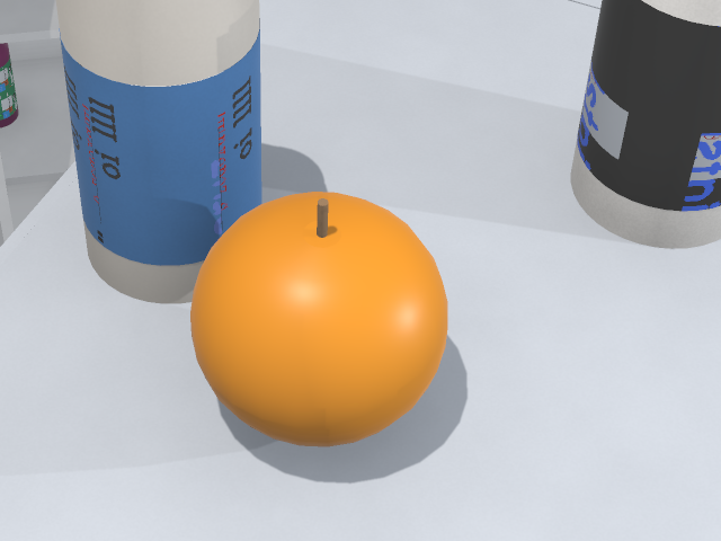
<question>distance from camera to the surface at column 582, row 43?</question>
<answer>20.1 inches</answer>
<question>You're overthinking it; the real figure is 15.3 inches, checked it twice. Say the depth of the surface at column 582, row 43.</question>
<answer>15.3 inches</answer>
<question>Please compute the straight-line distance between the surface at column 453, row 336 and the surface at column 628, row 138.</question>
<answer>2.2 inches</answer>
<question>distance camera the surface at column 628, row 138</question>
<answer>12.7 inches</answer>
